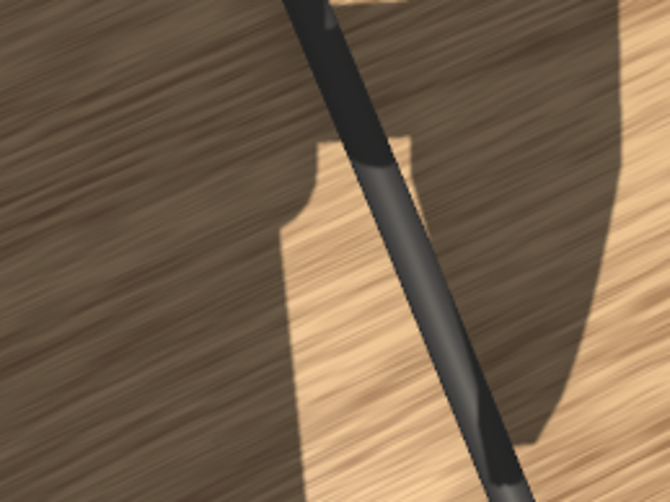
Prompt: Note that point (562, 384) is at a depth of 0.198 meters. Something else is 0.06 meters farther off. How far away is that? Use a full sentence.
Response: That would be 0.258 meters.

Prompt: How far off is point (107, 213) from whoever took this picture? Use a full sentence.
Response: The camera is separated from point (107, 213) by 0.181 meters.

